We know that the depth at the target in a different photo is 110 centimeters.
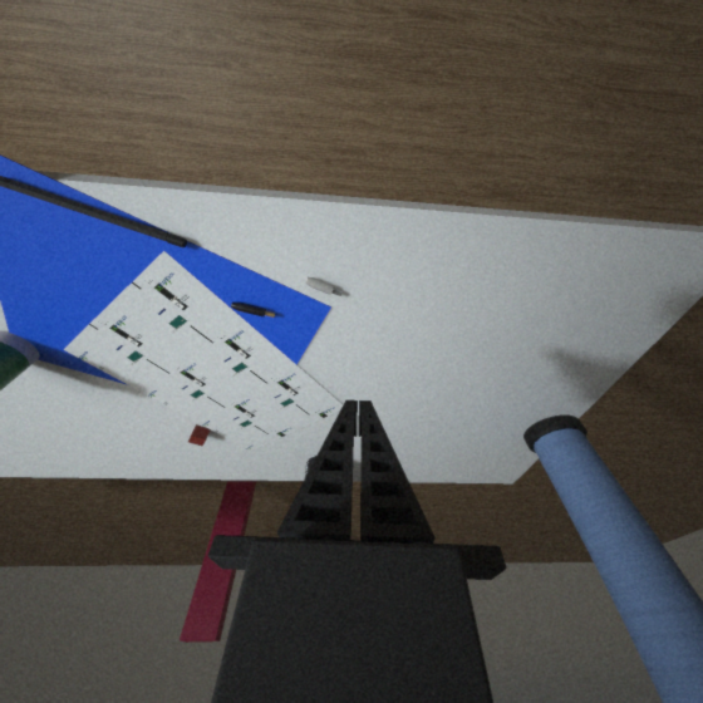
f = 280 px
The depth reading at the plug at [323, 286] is 29 centimeters.
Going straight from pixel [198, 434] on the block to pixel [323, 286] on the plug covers 33 centimeters.
